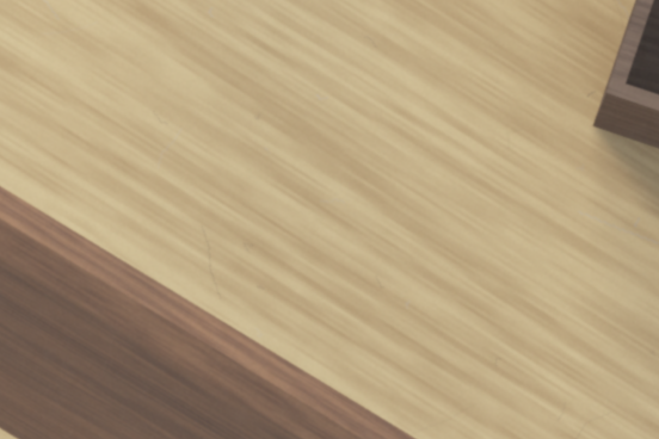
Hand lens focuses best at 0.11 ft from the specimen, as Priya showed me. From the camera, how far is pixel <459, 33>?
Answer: 4.5 ft
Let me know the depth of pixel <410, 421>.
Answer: 4.4 ft
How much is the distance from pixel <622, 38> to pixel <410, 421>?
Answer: 0.4 ft
